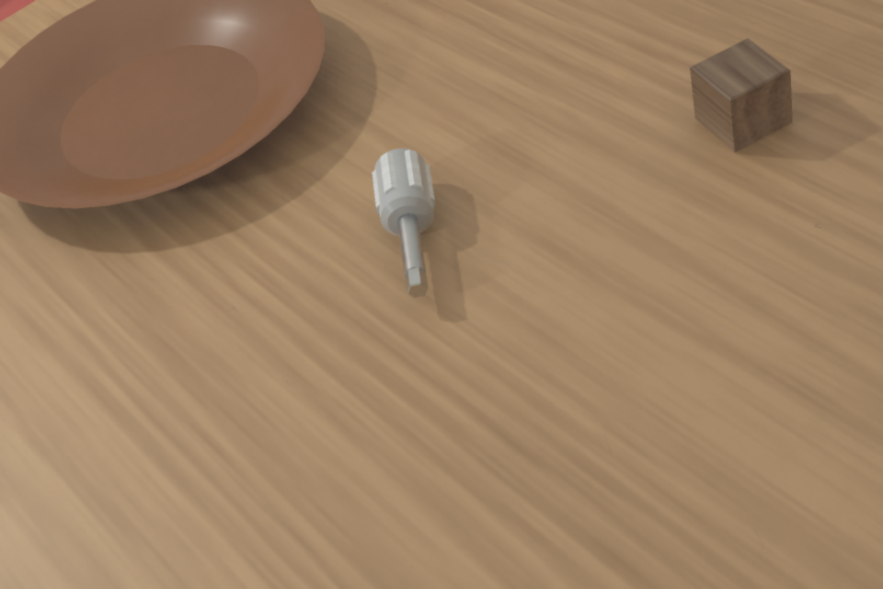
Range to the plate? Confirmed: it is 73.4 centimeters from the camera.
73.4 centimeters
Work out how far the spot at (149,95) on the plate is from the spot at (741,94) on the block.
32.7 centimeters
